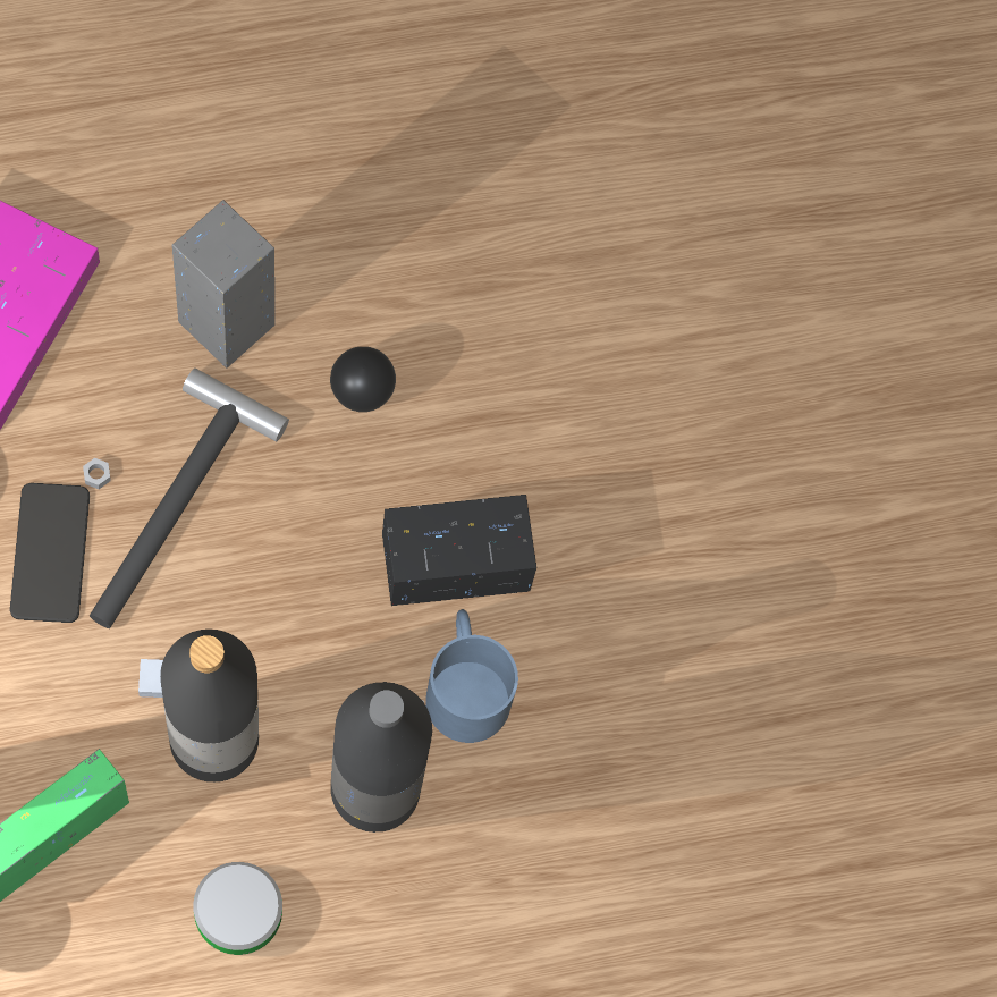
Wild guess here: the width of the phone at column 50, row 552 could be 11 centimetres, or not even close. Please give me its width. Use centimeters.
7 centimetres
